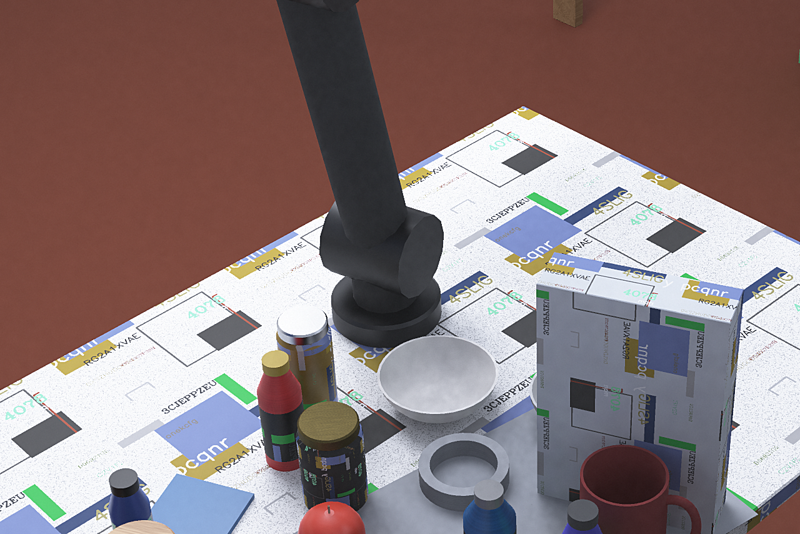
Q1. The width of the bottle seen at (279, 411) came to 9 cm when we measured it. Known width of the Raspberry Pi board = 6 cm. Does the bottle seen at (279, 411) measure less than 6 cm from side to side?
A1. No.

